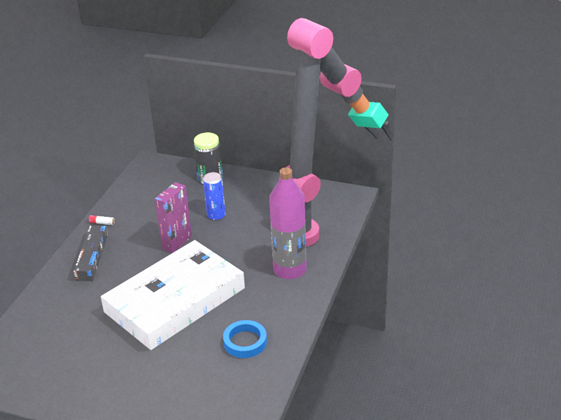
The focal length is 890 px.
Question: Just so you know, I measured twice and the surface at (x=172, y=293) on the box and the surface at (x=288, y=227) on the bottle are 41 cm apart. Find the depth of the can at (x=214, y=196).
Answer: around 307 cm

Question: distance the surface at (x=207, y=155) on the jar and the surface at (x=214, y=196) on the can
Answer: around 22 cm

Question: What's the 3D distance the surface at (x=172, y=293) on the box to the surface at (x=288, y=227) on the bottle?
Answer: 41 cm

